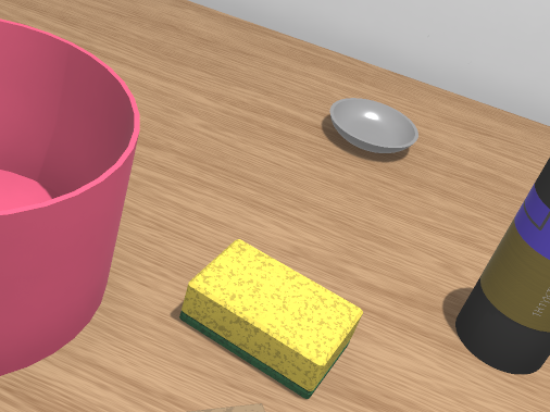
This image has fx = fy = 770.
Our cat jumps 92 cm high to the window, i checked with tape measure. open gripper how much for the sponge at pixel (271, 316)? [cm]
Close to 6.3 cm.
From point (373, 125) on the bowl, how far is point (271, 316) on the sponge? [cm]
Close to 31.9 cm.
